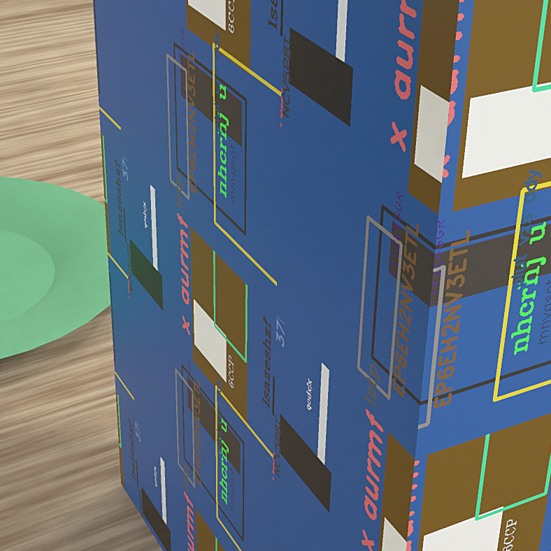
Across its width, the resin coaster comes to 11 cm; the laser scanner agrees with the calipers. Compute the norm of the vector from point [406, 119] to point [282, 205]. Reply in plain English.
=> Taking depth into account, point [406, 119] and point [282, 205] are 6.6 cm apart.
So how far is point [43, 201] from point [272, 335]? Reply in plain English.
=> Point [43, 201] and point [272, 335] are 38.5 cm apart.
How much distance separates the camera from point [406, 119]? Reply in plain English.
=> The distance from the camera to point [406, 119] is 24 cm.
